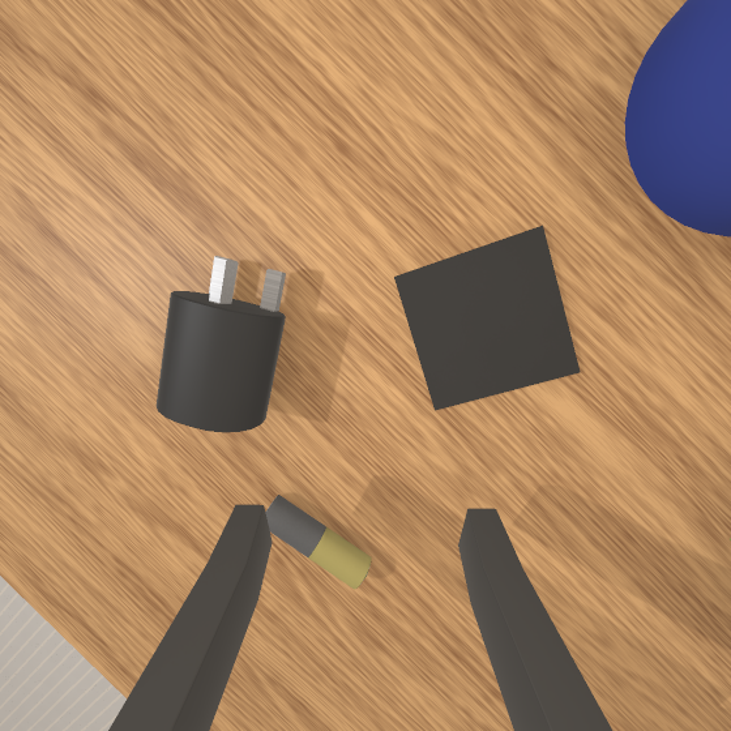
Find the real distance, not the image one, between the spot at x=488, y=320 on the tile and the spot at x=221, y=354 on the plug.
Around 0.097 m.
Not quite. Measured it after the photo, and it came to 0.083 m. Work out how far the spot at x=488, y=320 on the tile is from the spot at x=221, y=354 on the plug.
No need to estimate: it's 0.083 m.
